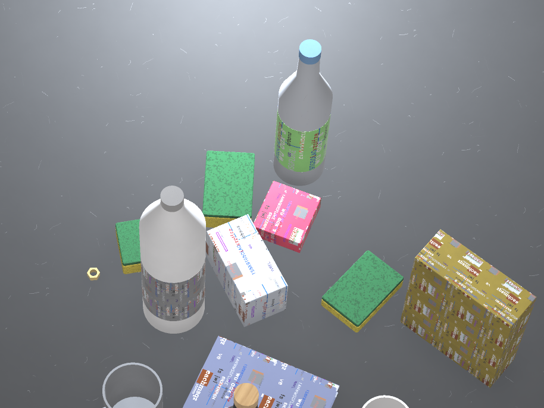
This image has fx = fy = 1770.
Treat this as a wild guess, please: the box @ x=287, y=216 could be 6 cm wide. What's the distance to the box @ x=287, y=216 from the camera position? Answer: About 257 cm.
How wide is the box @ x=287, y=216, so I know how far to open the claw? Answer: 8 cm or so.
